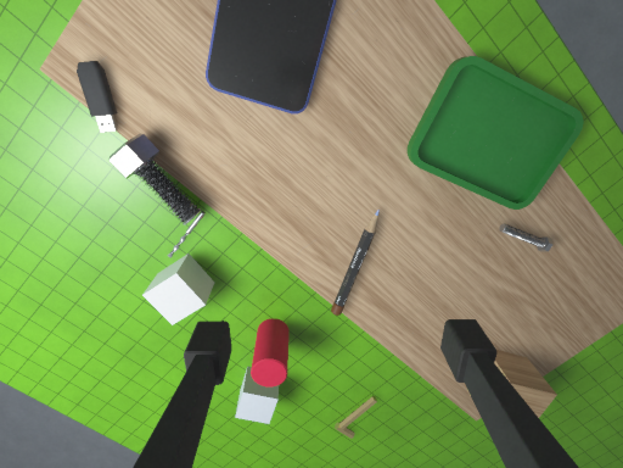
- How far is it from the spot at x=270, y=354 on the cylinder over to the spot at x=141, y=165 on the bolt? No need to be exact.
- Approximately 0.18 metres.
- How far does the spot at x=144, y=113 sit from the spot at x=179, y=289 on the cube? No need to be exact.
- Approximately 0.14 metres.
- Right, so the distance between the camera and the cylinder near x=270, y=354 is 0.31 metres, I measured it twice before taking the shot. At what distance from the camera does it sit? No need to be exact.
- 0.31 metres.
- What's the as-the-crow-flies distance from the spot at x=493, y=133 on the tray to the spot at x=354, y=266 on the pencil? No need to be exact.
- Approximately 0.16 metres.
